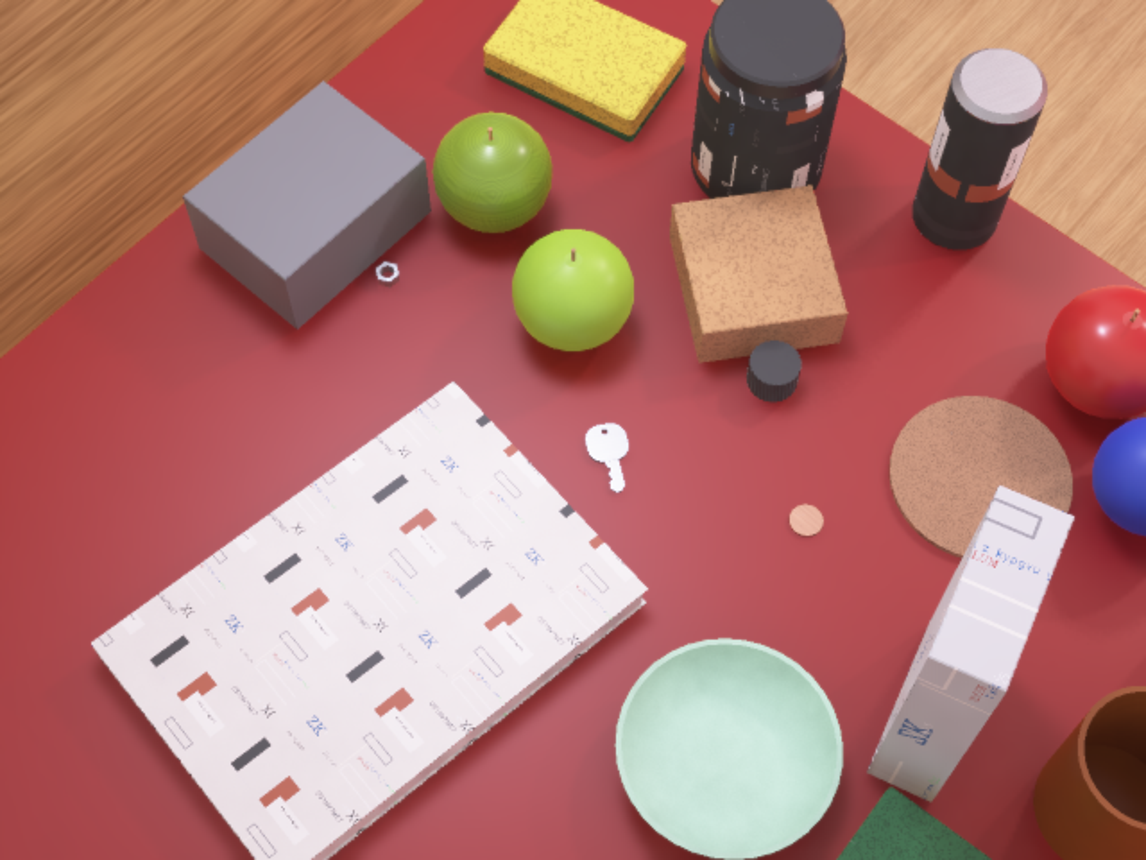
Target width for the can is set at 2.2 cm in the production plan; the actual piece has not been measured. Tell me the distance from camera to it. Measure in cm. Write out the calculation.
Real size: about 4.9 cm
Edges: (936, 135), (1019, 163)
Size in pixels = sqrt((1019 - 936)^2 + (163 - 135)^2) = 88 px
Focal length: about 1760 px
Depth = focal length * real size / size in pixels = 1760 * 4.9 / 88 = 98.0 cm
